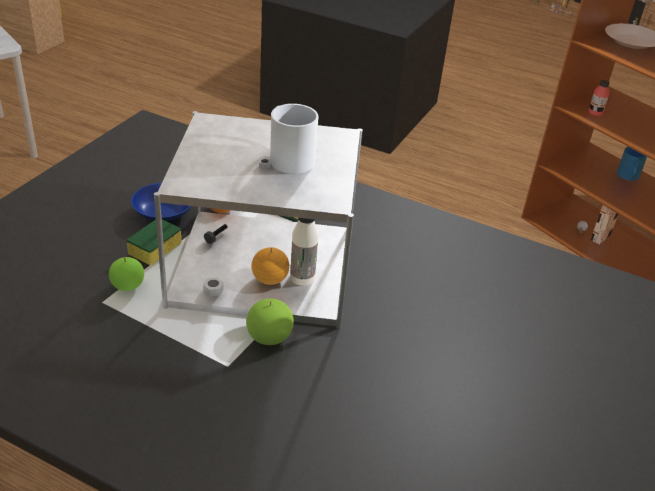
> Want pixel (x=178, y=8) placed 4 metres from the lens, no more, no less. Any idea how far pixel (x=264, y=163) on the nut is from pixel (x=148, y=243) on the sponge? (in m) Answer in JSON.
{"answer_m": 0.31}
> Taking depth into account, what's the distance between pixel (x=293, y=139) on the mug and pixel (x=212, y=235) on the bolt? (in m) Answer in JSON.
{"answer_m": 0.32}
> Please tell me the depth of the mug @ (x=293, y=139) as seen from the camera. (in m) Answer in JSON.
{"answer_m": 1.28}
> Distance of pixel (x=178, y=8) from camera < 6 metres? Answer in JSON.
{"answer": true}
